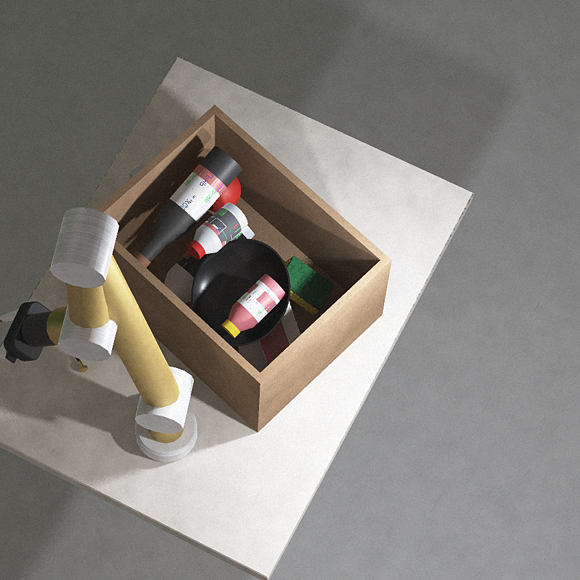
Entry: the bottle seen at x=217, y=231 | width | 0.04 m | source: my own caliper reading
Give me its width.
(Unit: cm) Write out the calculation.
Actual size = 4.0 cm, as given
So the width is 4.0 cm.
